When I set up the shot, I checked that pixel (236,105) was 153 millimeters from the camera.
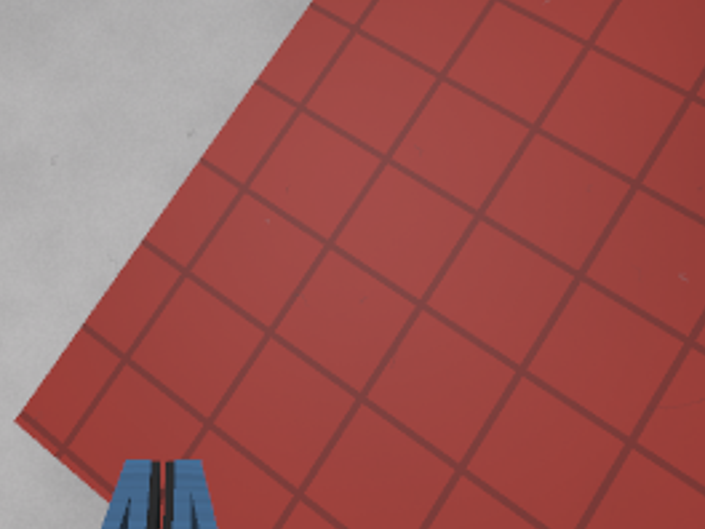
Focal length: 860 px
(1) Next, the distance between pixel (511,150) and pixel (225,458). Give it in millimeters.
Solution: 69 millimeters
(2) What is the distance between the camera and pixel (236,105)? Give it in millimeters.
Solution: 153 millimeters
